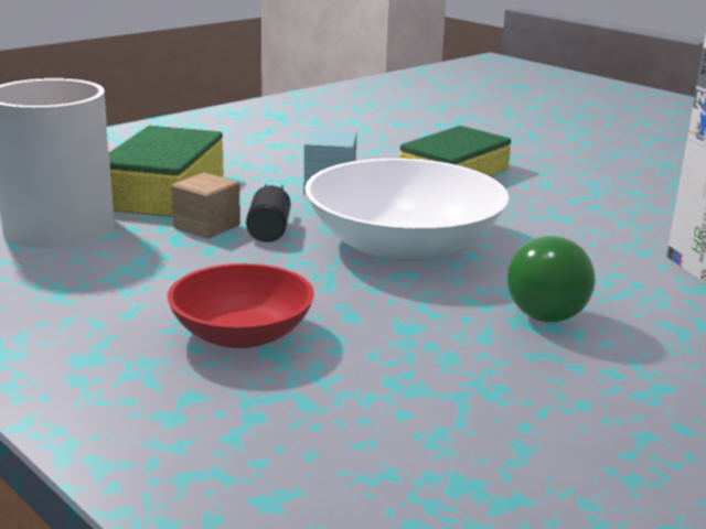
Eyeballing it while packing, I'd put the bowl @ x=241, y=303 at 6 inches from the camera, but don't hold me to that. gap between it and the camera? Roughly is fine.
23 inches
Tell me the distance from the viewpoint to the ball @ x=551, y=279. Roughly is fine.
22 inches
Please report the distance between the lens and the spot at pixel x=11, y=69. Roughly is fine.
183 inches
